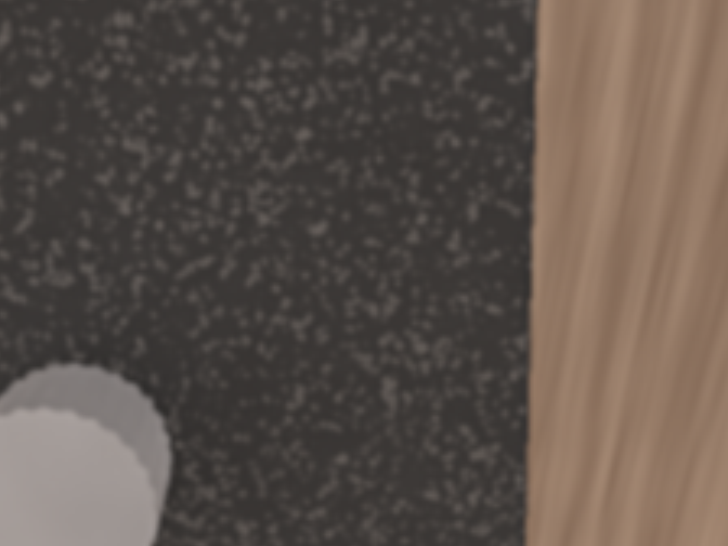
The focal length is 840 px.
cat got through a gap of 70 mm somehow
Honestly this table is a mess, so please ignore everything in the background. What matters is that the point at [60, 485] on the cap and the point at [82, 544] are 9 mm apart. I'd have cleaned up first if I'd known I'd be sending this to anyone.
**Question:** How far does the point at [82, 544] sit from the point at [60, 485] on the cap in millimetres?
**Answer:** 9 mm.

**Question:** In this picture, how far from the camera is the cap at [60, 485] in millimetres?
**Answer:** Roughly 103 mm.

